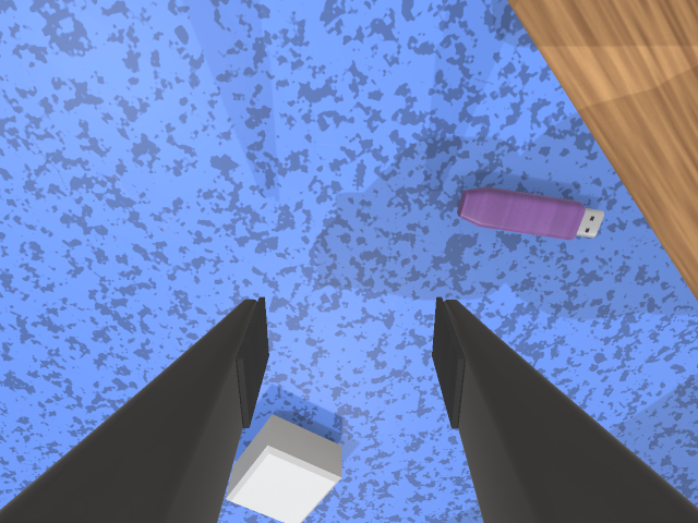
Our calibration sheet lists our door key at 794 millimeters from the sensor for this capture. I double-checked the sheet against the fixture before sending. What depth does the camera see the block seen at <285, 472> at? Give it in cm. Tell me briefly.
16 centimeters.
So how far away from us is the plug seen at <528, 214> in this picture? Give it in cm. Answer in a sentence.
The depth is 13.5 centimeters.
